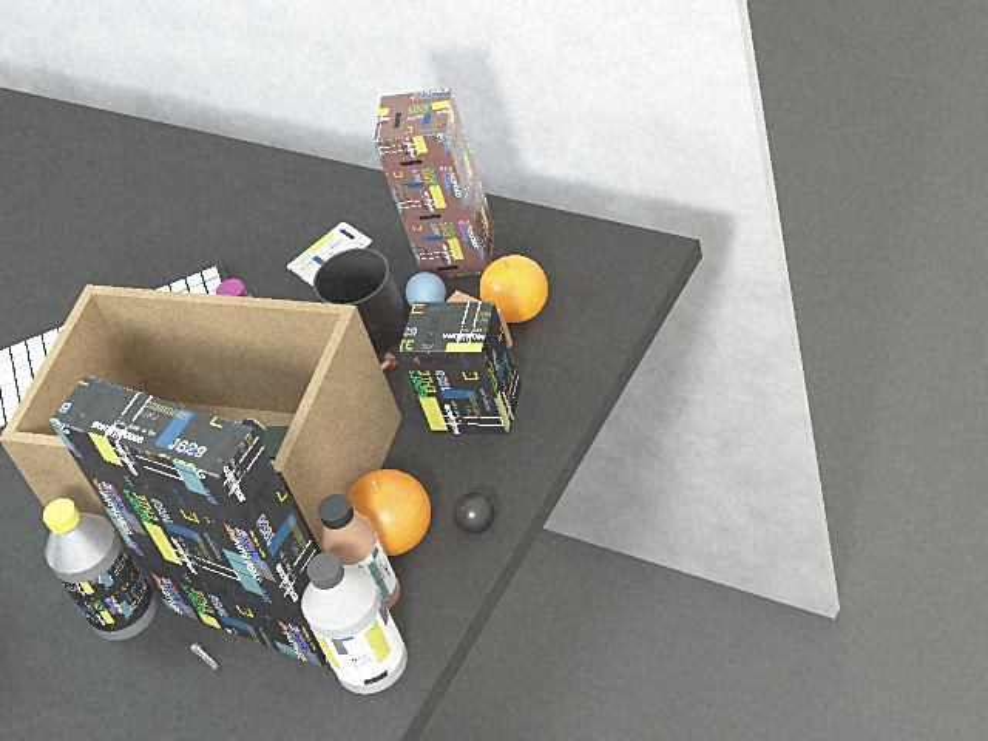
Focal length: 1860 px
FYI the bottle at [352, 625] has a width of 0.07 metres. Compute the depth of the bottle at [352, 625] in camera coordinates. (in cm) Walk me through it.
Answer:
True span = 7.0 cm, as given
Edges: (316, 638), (385, 604)
Span in pixels = sqrt((385 - 316)^2 + (638 - 604)^2) = 77 px
Depth = focal length * true span / span in pixels = 1860 * 7.0 / 77 = 169.1 cm
